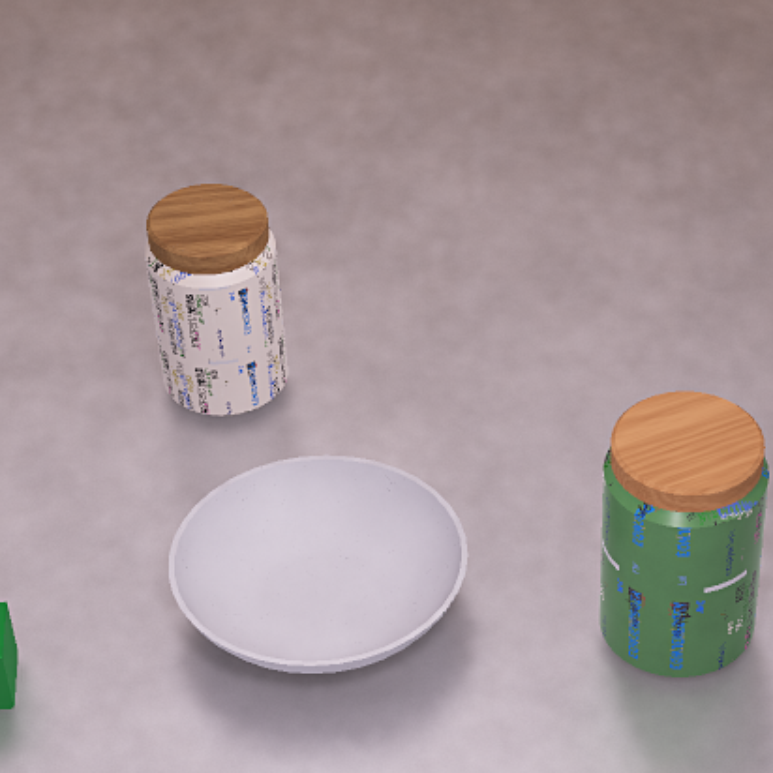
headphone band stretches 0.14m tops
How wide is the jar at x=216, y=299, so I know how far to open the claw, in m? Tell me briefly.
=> Probably around 0.07m.
